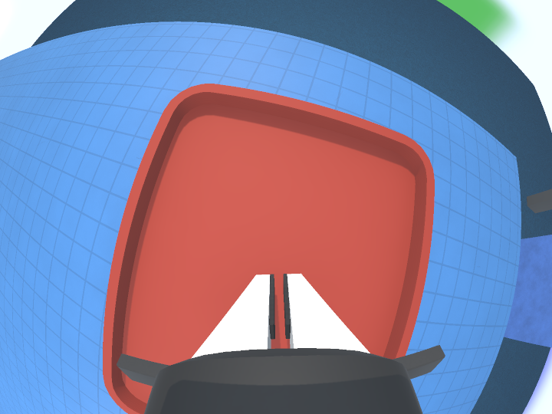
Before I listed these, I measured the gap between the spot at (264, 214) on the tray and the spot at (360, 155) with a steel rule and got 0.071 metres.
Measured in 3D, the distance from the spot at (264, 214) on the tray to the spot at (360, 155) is 0.071 metres.
